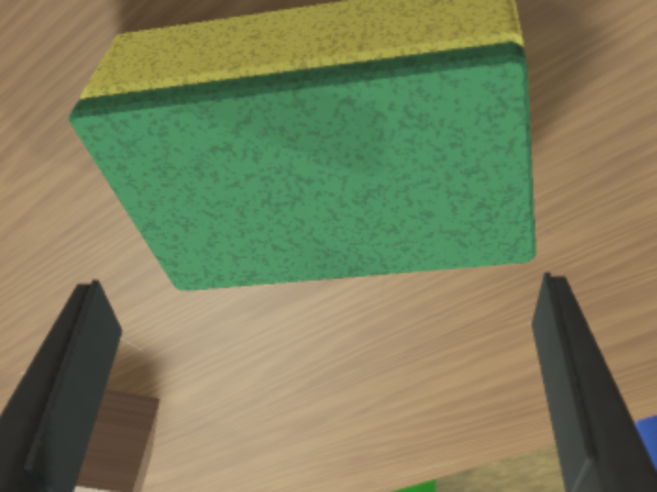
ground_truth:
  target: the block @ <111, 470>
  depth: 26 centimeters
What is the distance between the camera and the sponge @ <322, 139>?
about 13.1 centimeters
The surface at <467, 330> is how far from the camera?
about 22.7 centimeters
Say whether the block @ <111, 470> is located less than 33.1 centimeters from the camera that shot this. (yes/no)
yes
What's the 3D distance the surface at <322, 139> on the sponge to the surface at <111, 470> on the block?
about 18 centimeters
